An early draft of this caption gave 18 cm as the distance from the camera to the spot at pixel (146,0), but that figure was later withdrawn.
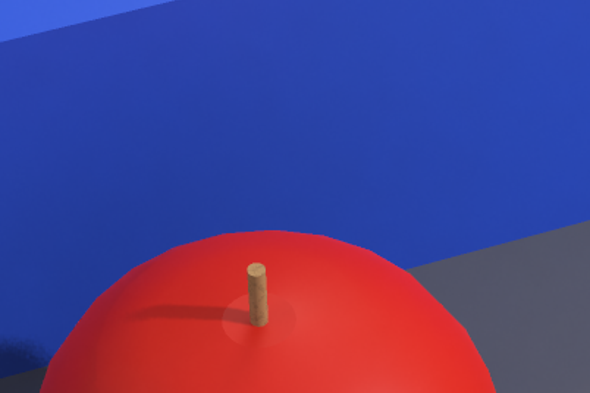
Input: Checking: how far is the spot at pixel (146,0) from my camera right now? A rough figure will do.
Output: 33 cm.
